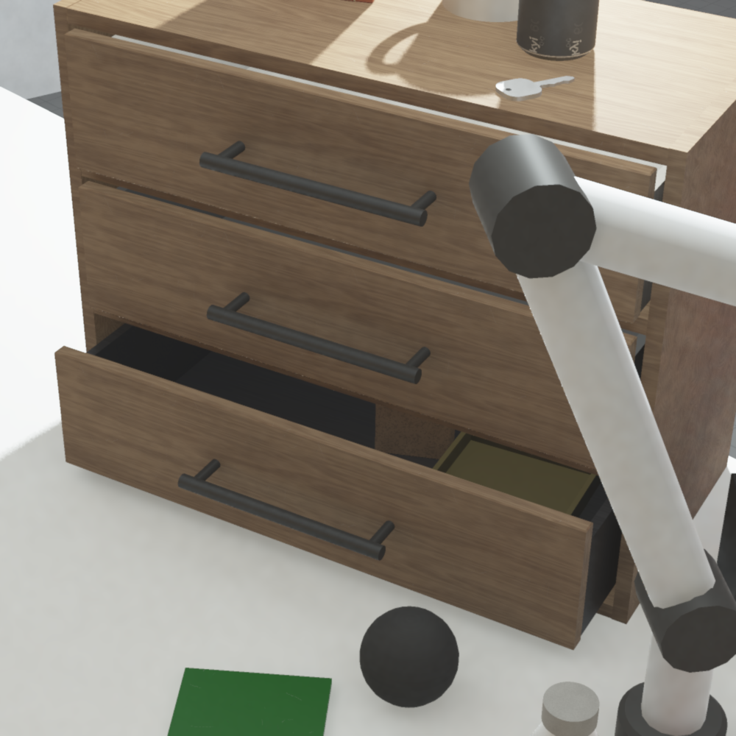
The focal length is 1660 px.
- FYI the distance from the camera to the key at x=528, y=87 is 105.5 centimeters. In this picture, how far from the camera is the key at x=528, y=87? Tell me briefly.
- 105.5 centimeters, going by the figure you gave.
